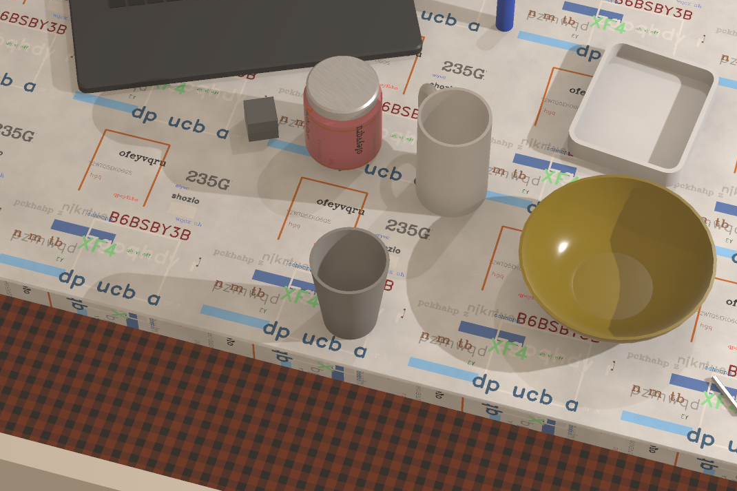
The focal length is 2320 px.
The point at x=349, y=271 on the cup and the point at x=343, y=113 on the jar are 0.5ft apart.
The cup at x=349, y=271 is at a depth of 7ft.
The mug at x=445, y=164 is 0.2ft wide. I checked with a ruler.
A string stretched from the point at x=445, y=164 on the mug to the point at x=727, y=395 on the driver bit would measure 1ft.
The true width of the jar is 0.2ft.
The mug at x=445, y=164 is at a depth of 6.4ft.
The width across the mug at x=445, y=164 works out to 0.2ft.
